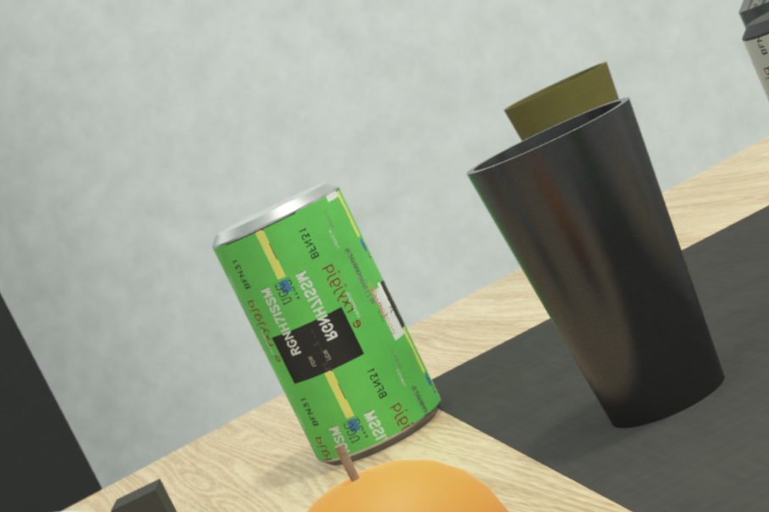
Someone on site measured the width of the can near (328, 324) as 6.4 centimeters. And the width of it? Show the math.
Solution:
Physical span ≈ 6.4 cm (from the question)
So the width is 6.4 cm.
